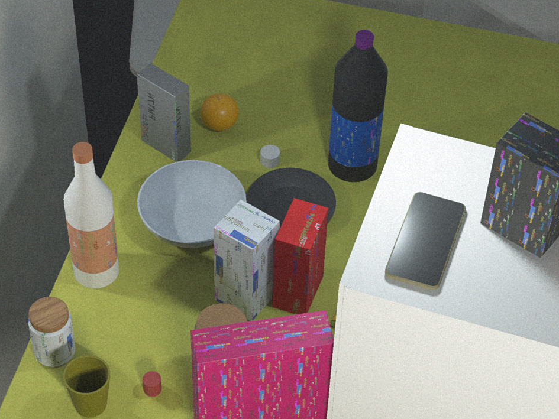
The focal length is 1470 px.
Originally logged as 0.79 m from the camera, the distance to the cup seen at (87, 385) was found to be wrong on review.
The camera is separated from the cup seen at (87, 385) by 2.29 m.
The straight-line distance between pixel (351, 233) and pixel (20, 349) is 1.04 m.
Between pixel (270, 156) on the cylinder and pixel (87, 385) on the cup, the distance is 0.55 m.
